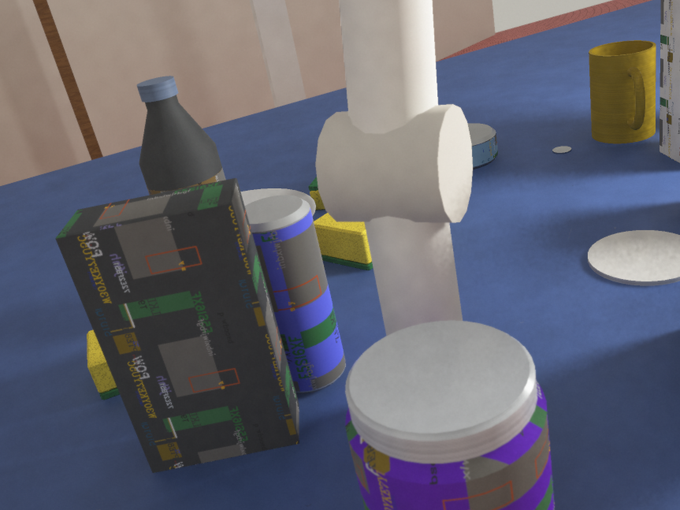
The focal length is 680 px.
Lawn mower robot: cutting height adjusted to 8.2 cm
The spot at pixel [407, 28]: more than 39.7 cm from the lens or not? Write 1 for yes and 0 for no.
0
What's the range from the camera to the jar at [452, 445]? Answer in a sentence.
The jar at [452, 445] is at a depth of 25.1 cm.
